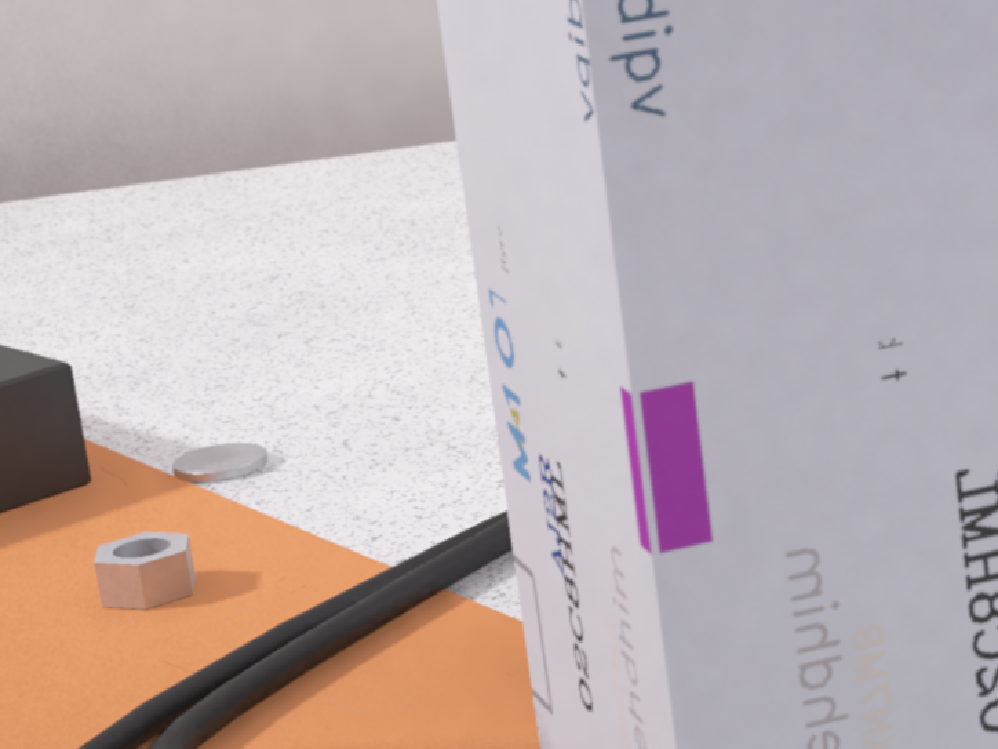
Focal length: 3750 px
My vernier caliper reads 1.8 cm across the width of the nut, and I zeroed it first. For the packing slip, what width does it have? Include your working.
Real size ≈ 1.8 cm (from the question)
There's nothing to calculate: the width is 1.8 cm.
